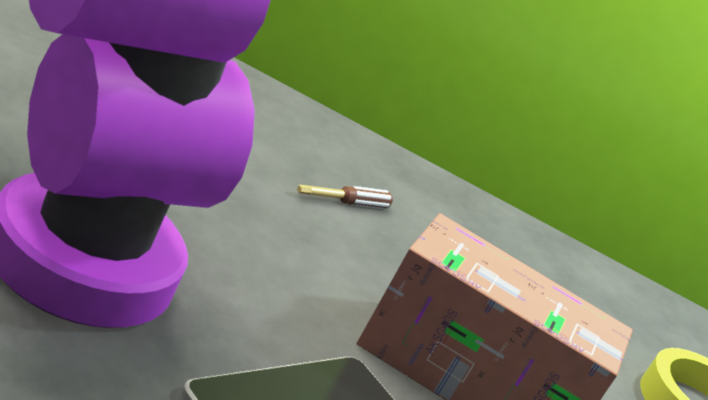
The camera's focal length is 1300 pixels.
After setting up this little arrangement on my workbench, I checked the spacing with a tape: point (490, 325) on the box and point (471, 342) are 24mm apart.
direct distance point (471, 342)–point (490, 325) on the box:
24mm
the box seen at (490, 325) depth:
1059mm
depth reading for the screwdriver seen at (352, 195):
1307mm
